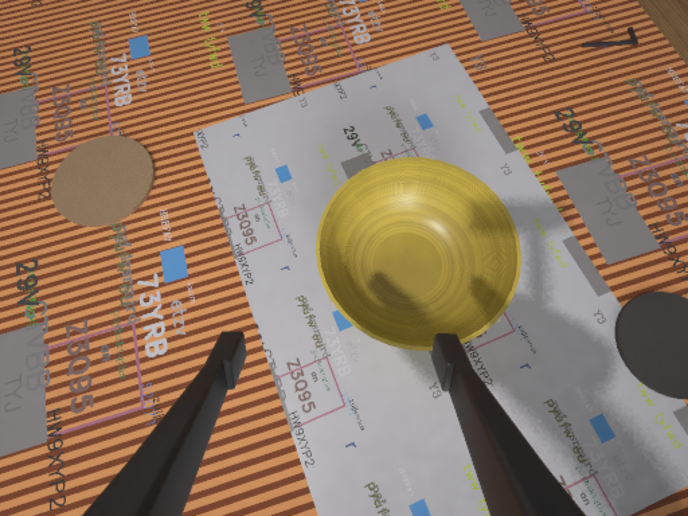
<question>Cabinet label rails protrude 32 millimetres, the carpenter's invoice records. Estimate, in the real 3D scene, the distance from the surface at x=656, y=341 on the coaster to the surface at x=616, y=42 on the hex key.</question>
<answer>326 millimetres</answer>
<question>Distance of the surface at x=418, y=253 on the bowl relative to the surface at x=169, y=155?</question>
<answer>274 millimetres</answer>
